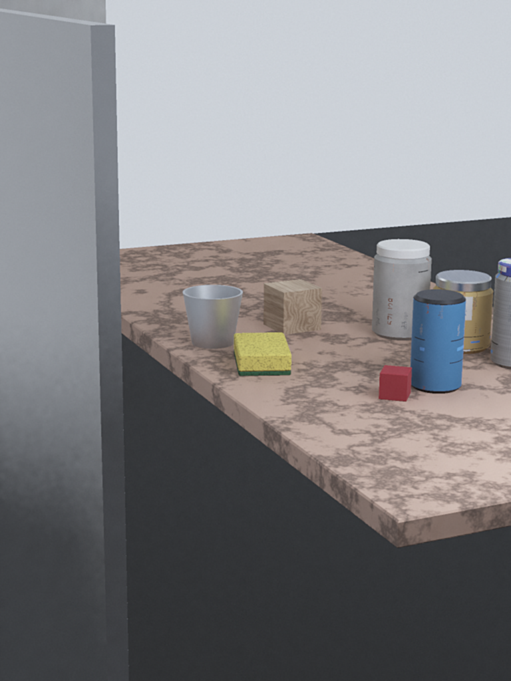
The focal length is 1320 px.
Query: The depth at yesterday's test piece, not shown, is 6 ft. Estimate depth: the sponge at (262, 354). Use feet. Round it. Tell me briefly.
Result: Measured from the camera, the sponge at (262, 354) is 6 ft away.
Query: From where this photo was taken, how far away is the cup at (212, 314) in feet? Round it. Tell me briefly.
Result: Seen from the camera, the cup at (212, 314) lies at a depth of 6 ft.
